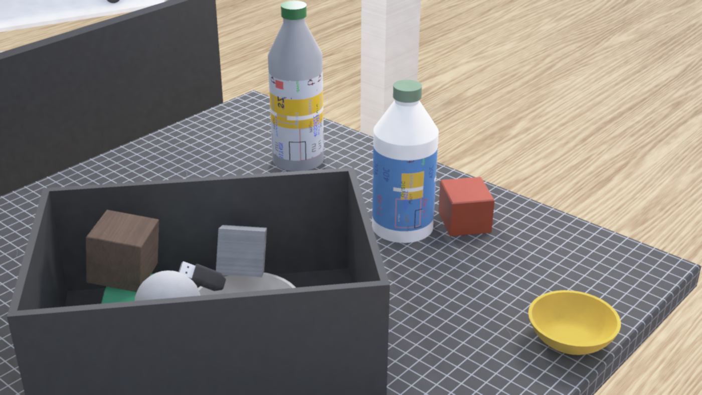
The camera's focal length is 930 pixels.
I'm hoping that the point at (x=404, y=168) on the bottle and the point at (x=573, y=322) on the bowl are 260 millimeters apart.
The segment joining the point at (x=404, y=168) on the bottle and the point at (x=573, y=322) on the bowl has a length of 233 millimeters.
